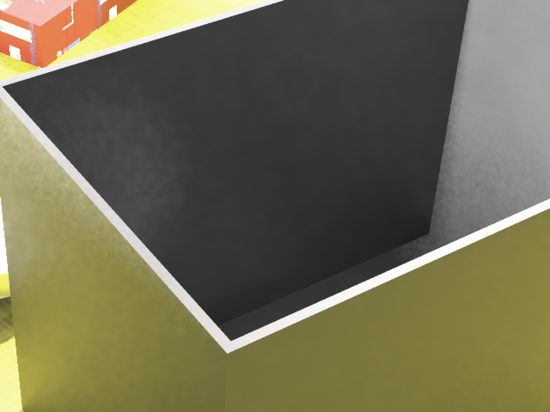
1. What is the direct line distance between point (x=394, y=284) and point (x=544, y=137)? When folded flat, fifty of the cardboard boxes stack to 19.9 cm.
26.2 cm.
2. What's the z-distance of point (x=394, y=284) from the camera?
50.6 cm.
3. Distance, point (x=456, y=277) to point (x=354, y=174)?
25.6 cm.
